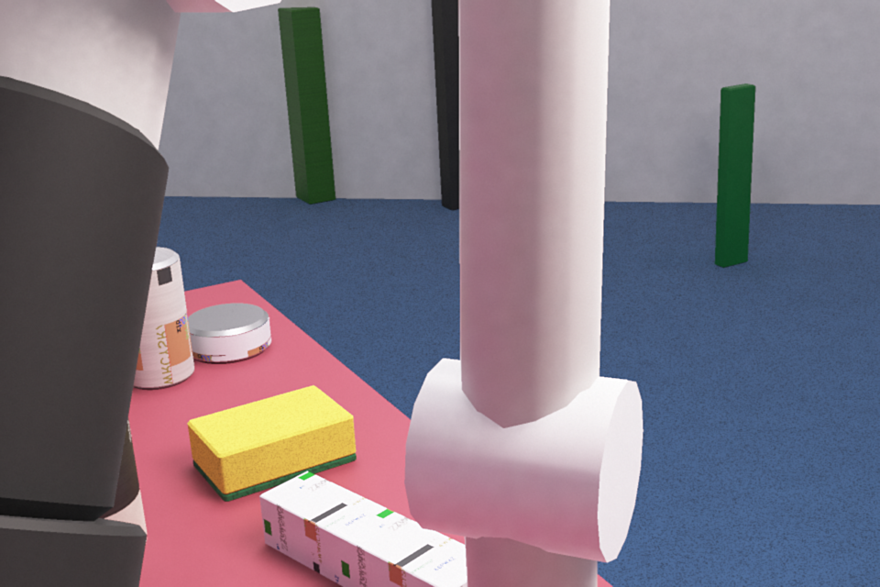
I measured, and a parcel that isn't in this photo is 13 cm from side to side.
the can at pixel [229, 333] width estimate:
7.7 cm
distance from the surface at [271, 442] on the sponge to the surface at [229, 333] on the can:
25.7 cm
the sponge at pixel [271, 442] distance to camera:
86.5 cm
